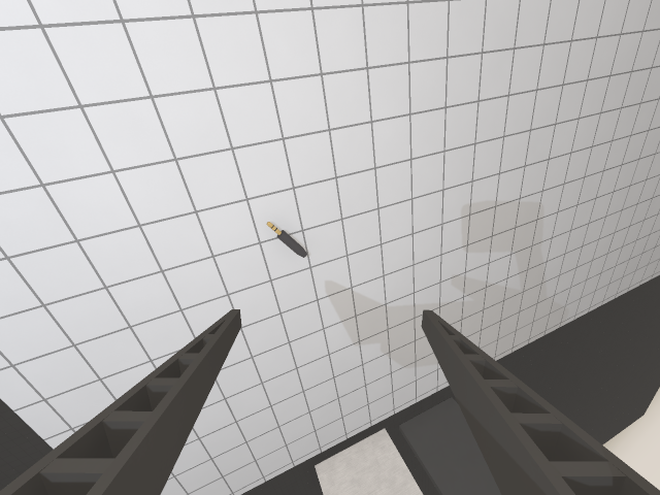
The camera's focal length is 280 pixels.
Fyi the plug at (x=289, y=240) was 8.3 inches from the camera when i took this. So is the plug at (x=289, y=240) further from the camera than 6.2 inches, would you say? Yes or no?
yes
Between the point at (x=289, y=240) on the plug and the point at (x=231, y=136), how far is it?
~3.2 inches
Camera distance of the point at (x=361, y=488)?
~51.5 inches
